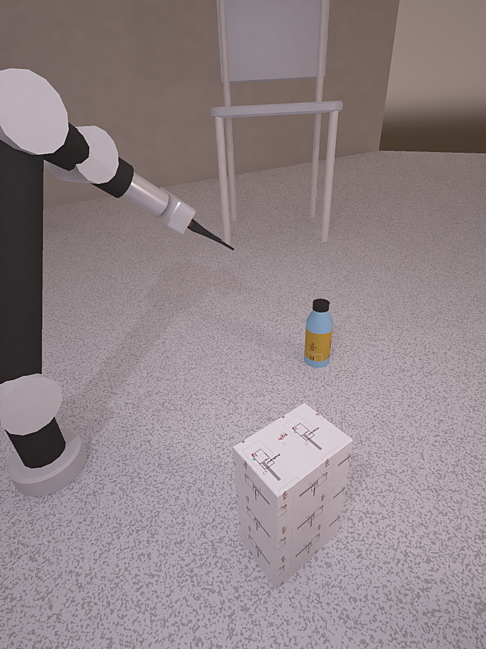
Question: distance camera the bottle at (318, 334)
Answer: about 25 inches

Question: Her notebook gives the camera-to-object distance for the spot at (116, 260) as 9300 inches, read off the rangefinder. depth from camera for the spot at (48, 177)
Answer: about 84 inches

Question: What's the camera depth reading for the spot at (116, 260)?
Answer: I think there's been a mix-up: it looks like 50 inches, not 9300 inches.

